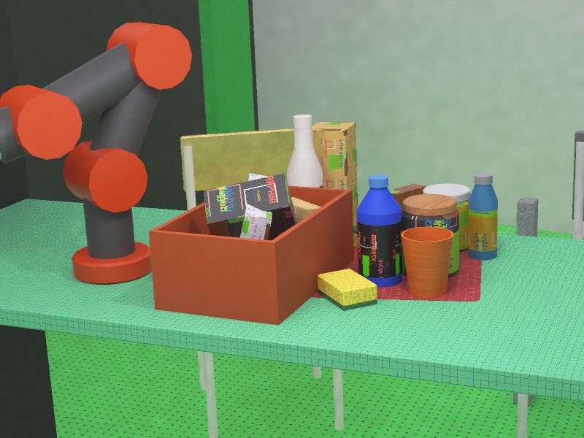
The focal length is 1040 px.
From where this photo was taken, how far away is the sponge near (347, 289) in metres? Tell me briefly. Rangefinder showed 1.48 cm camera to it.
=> It looks closer to 1.48 m, so I'd double-check that 1.48 cm.
